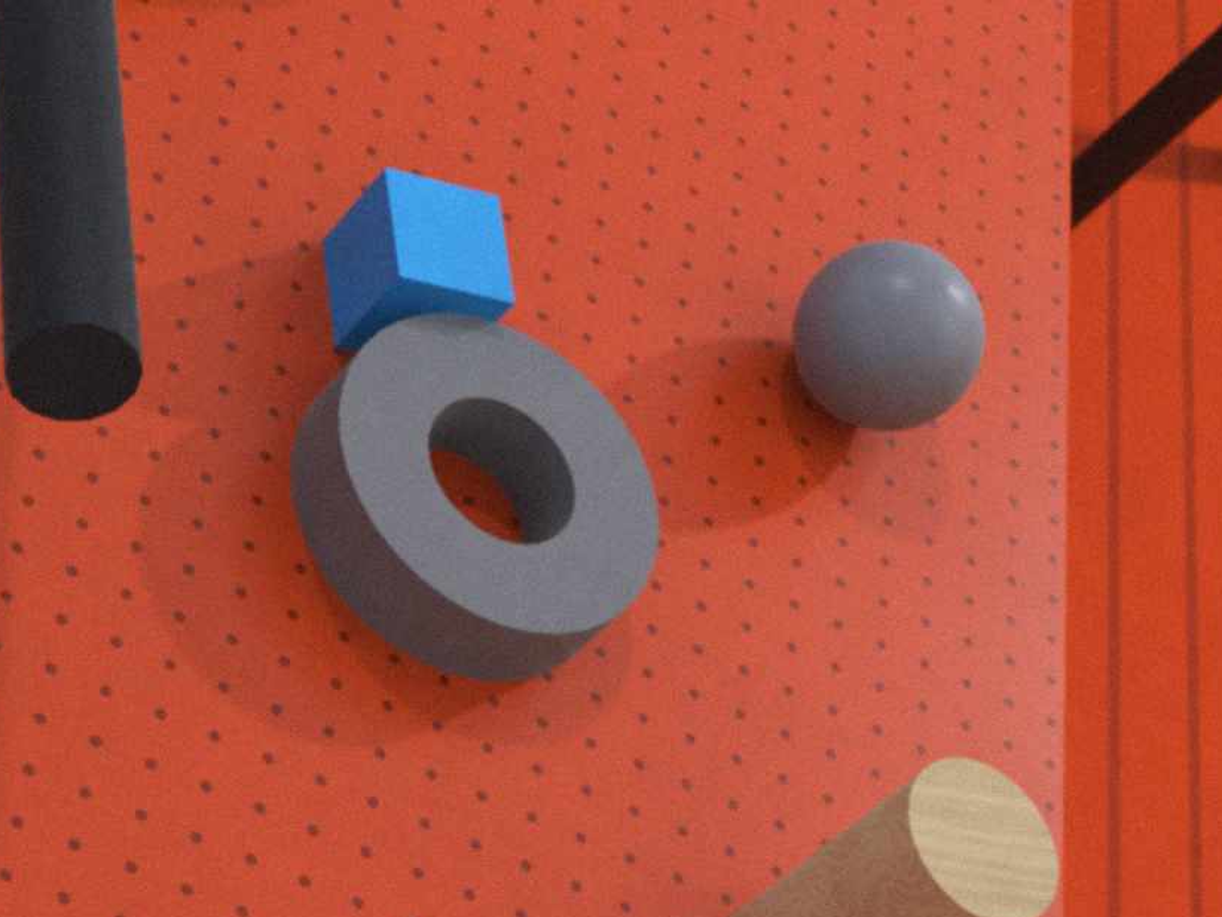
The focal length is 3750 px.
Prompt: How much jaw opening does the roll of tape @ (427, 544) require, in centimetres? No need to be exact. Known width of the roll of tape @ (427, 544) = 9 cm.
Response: It's 9 cm, as stated.

